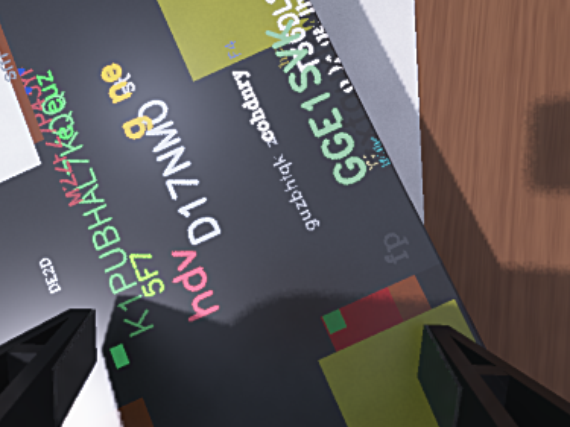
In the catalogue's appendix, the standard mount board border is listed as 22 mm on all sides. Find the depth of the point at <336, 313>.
Close to 143 mm.

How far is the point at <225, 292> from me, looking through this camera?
Maybe 145 mm.

